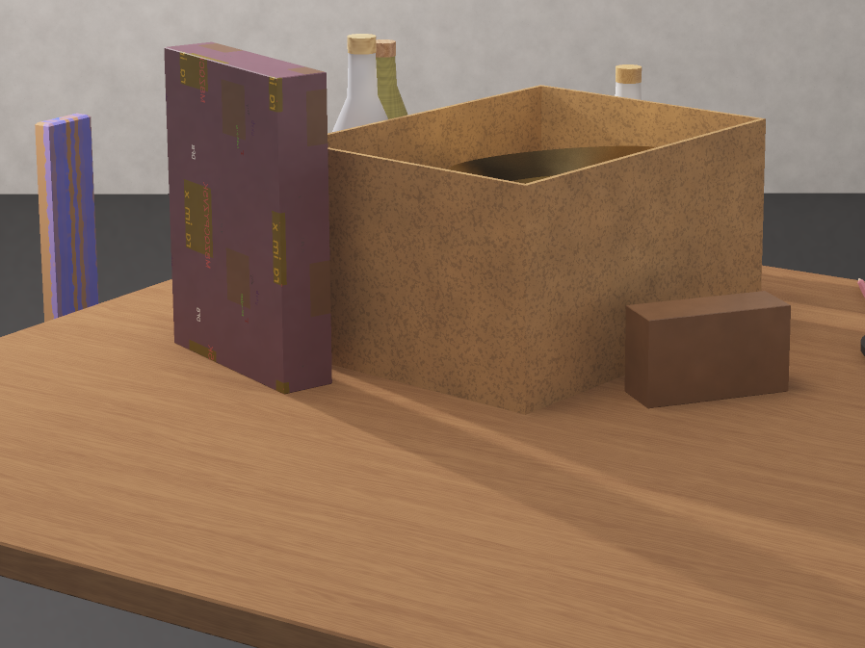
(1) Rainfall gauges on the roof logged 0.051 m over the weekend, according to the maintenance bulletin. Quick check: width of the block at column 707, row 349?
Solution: 0.1 m
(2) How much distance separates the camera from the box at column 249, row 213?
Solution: 2.22 m
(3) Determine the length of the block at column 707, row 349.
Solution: 0.16 m
